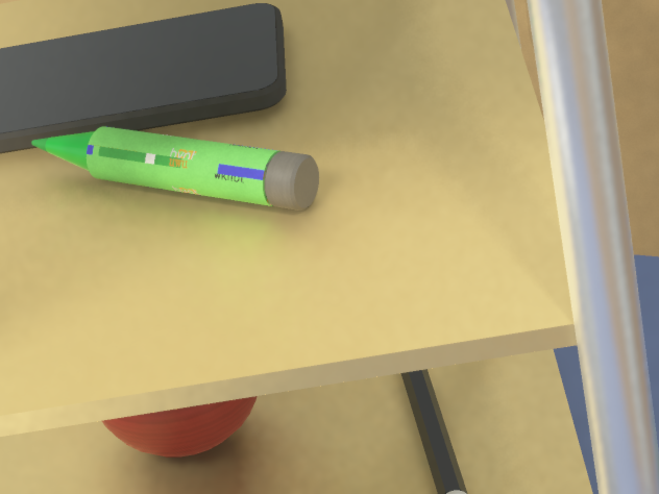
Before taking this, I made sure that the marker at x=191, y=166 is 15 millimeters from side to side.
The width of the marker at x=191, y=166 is 15 millimeters.
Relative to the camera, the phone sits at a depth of 648 millimeters.
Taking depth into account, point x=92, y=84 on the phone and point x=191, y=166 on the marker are 75 millimeters apart.
